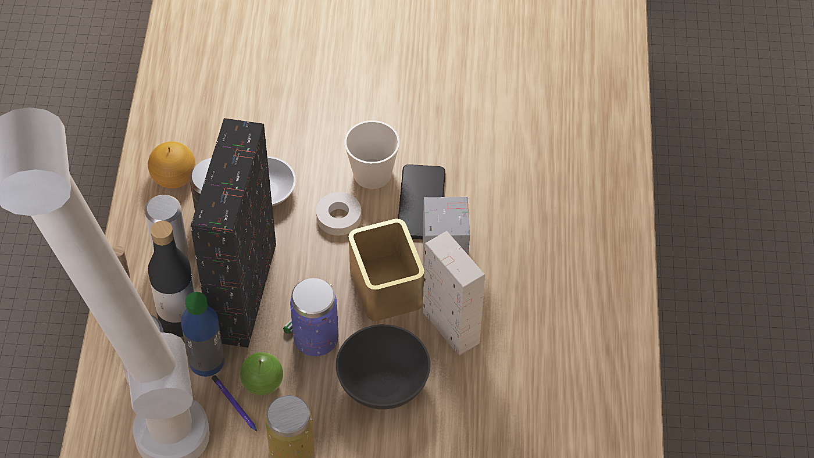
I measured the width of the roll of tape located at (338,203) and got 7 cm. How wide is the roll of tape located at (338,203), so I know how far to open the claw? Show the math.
Physical size ≈ 7.0 cm (as stated)
No estimate is needed, so the answer is 7.0 cm.
